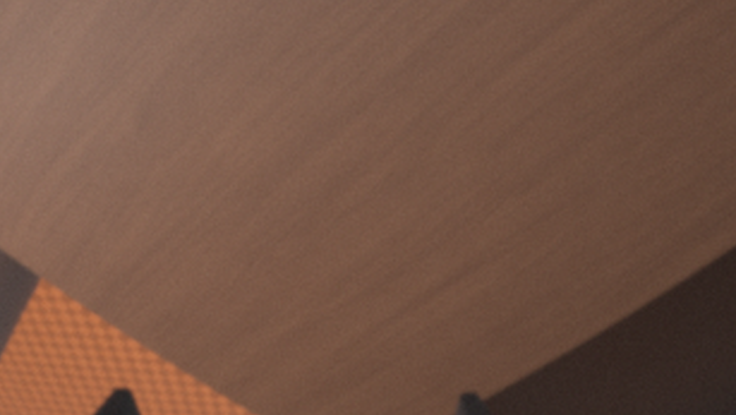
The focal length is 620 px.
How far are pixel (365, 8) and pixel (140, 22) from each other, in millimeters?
113
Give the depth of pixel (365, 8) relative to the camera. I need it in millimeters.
293
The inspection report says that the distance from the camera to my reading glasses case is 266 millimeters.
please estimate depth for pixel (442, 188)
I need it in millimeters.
351
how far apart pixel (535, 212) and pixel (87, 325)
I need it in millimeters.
1299
